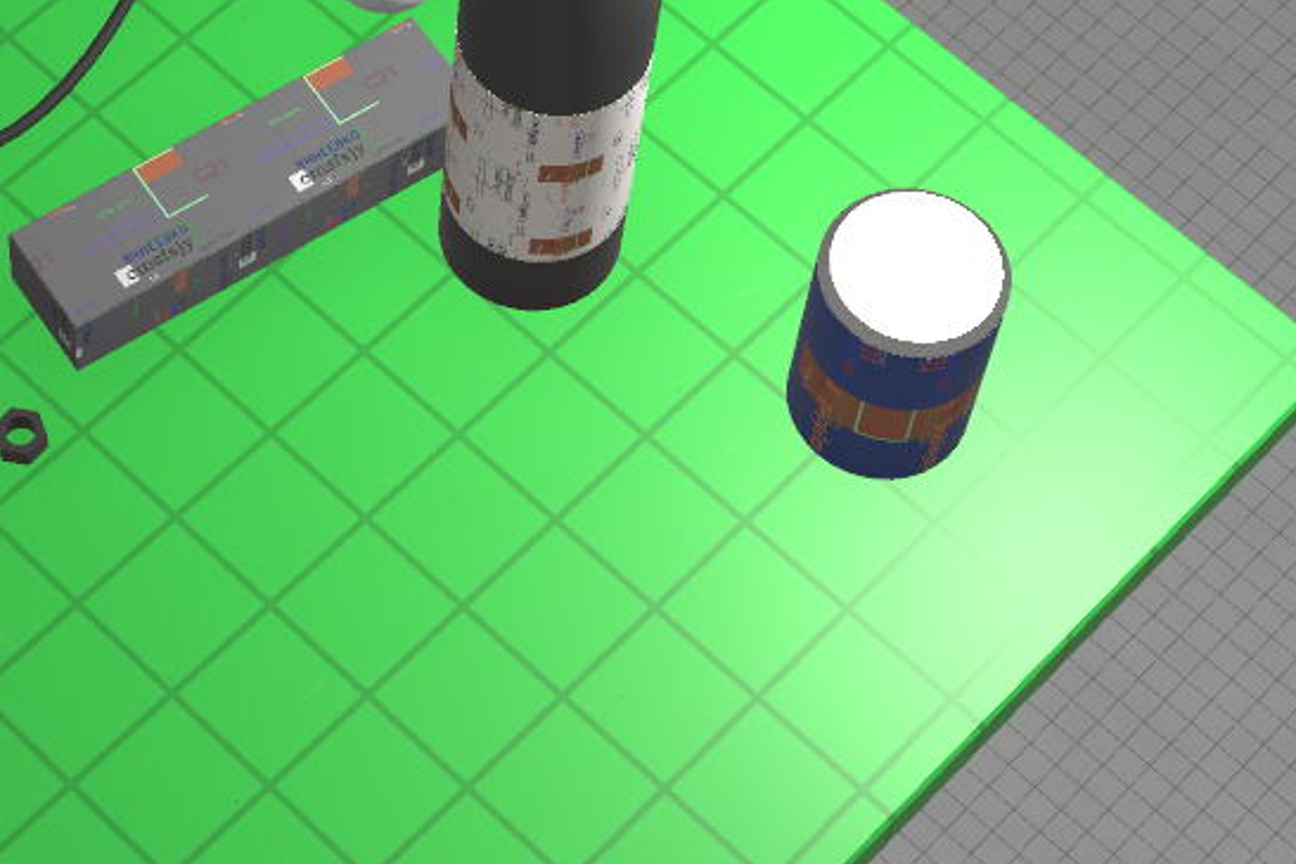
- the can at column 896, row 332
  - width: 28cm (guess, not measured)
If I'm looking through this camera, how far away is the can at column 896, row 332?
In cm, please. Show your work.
Actual size ≈ 7.1 cm
Edge pixels: (806, 304), (986, 363)
Size in pixels = sqrt((986 - 806)^2 + (363 - 304)^2) = 189 px
Focal length ≈ 4050 px
Depth = focal length * actual size / size in pixels = 4050 * 7.1 / 189 = 152.1 cm
